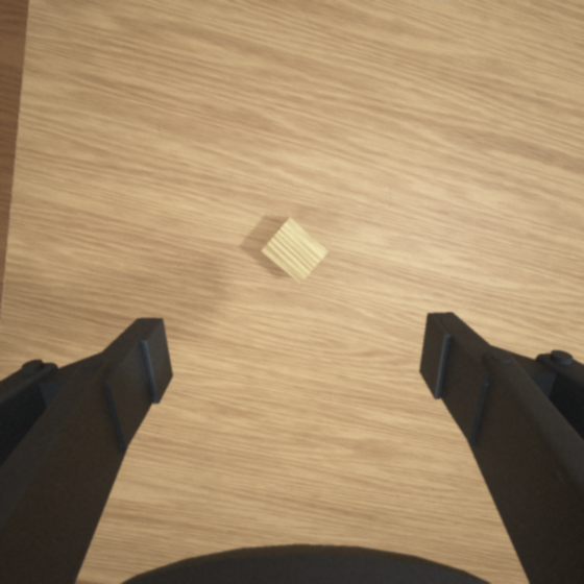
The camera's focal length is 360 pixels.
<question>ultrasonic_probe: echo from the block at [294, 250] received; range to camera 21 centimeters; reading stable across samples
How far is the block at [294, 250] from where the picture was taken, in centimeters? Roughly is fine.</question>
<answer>21 centimeters from the camera.</answer>
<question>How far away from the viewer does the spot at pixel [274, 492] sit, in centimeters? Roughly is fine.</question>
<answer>It's 27 centimeters away.</answer>
